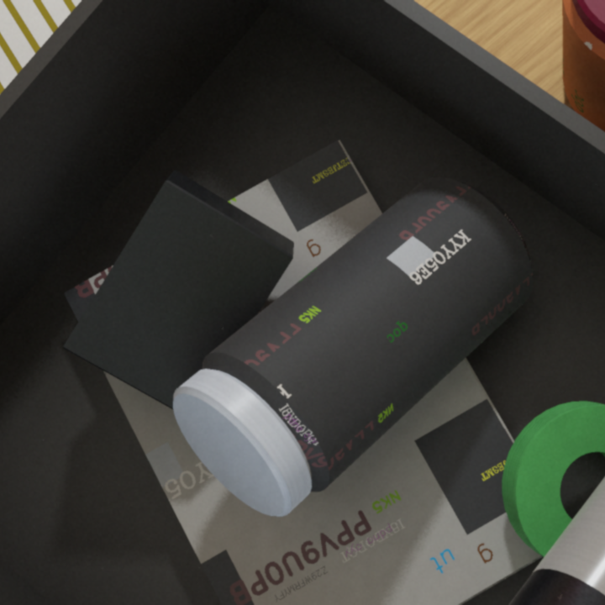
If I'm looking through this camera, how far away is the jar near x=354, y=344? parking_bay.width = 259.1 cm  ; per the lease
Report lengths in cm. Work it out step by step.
Physical size ≈ 6.8 cm
Opposite edges: (300, 280), (415, 403)
Apparent size = √((415 − 300)² + (403 − 280)²) = 168 px
Focal length ≈ 1310 px
Depth = focal length × physical size ÷ apparent size = 1310 × 6.8 ÷ 168 = 53.0 cm
